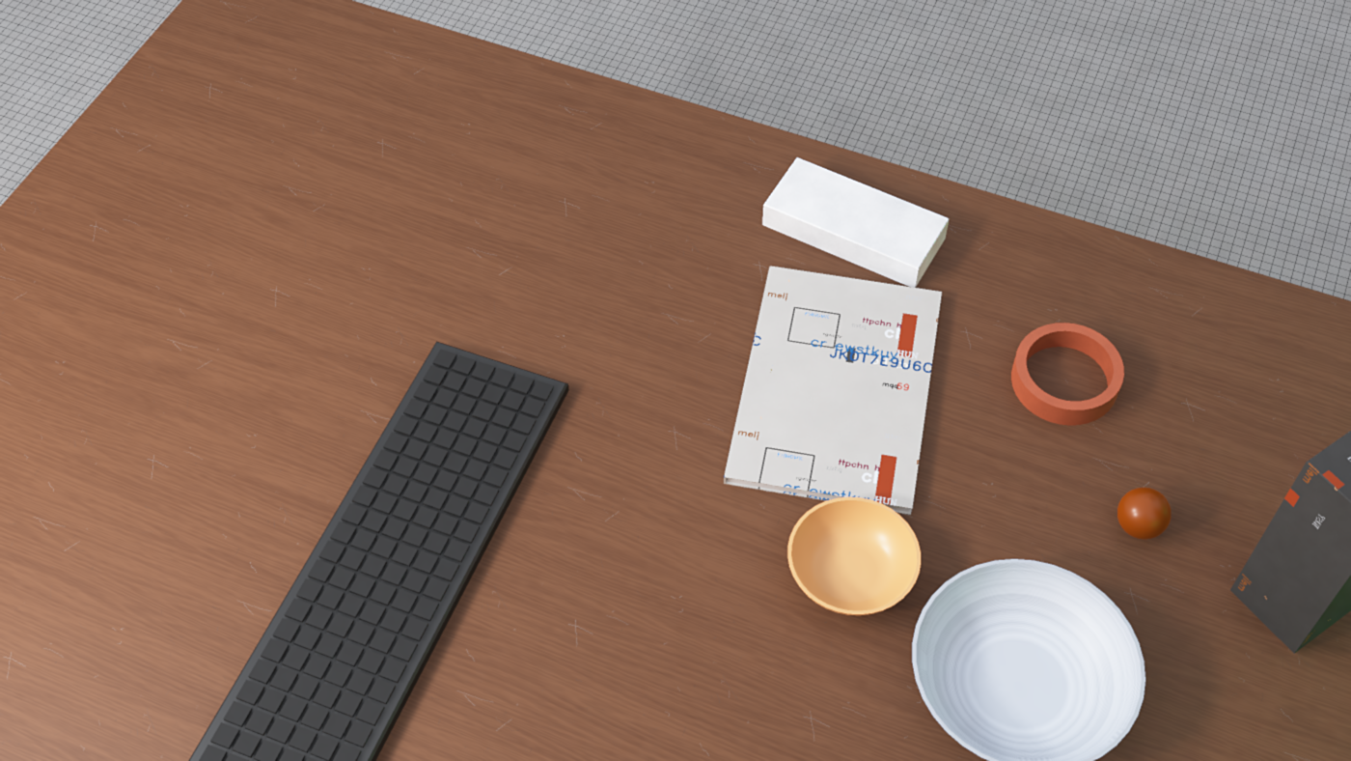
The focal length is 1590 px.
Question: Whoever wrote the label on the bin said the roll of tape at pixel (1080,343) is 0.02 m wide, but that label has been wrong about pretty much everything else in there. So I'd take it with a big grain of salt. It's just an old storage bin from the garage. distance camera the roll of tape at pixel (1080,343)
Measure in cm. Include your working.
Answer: True span ≈ 9.3 cm
Edges: (1016, 353), (1117, 394)
Span in pixels = √((1117 − 1016)² + (394 − 353)²) = 109 px
Depth = focal length × true span / span in pixels = 1590 × 9.3 / 109 = 135.7 cm
